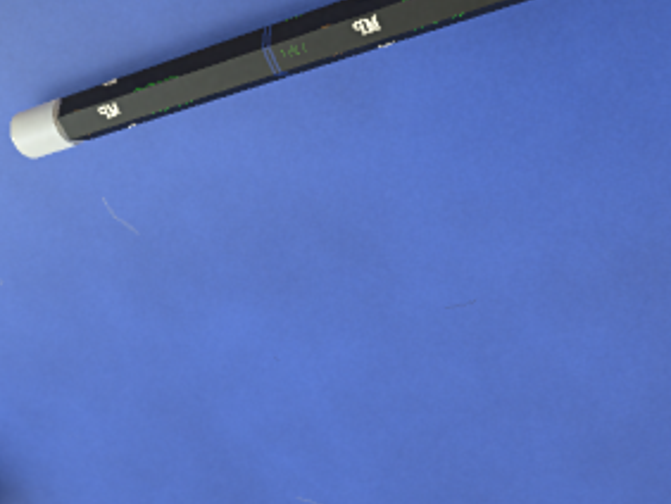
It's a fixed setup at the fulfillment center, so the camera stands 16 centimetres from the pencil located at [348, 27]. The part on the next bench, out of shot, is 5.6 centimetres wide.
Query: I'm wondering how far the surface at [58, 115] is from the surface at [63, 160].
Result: 2 centimetres
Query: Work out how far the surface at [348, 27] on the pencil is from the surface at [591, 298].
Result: 7.3 centimetres
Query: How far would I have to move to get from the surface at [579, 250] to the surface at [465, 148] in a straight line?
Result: 3 centimetres
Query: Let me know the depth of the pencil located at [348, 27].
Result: 16 centimetres
